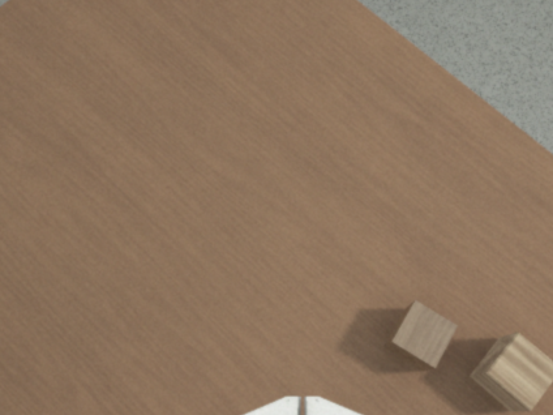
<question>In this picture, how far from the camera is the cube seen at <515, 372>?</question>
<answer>Approx. 36 cm</answer>
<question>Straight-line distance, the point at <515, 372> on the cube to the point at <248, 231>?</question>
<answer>Approx. 21.2 cm</answer>
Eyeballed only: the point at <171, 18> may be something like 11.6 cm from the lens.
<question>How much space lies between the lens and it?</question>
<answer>Approx. 49.7 cm</answer>
